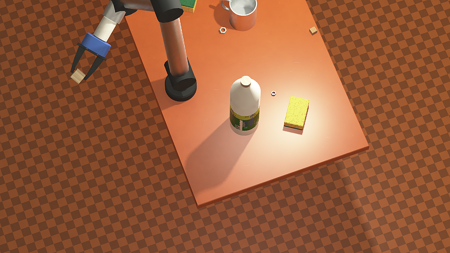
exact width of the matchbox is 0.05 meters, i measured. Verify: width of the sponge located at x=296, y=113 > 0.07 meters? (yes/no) No.
